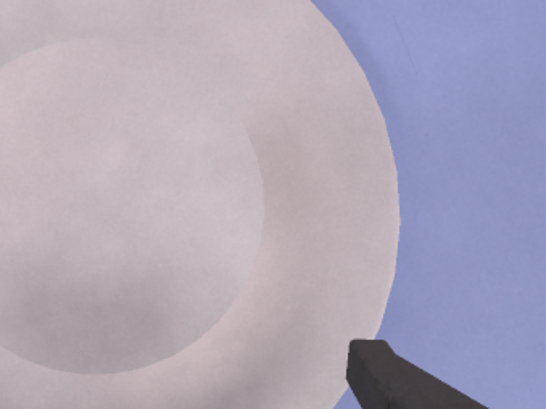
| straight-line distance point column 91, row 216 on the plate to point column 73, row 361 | 5.5 cm |
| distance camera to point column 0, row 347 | 21.1 cm |
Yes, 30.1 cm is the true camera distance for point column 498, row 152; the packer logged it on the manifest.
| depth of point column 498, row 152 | 30.1 cm |
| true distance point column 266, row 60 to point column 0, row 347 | 16.4 cm |
